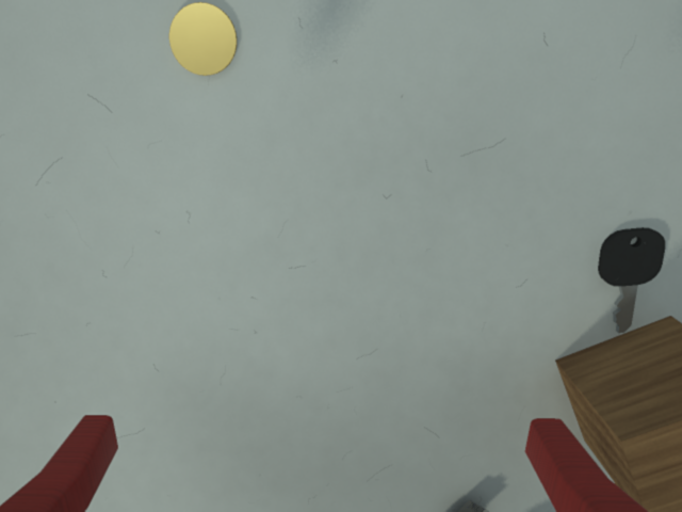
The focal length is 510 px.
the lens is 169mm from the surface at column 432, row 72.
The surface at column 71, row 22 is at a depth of 155mm.
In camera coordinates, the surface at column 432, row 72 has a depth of 169mm.
